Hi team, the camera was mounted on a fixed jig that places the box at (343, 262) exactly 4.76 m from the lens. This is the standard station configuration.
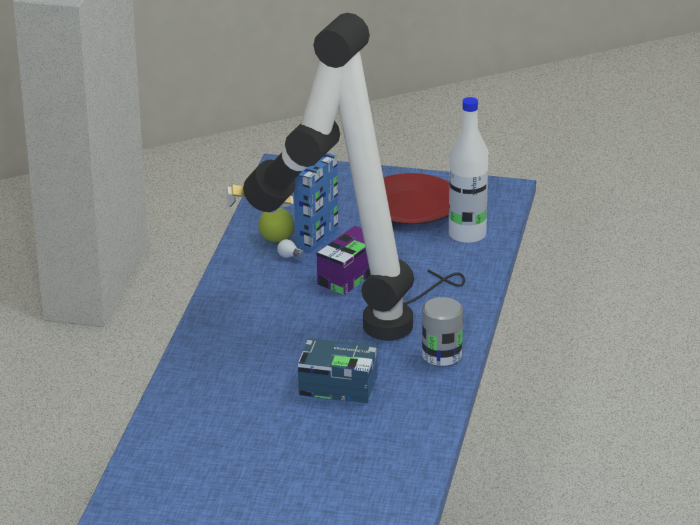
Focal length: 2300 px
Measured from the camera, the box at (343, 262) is 4.76 m away.
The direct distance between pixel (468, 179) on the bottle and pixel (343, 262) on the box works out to 0.35 m.
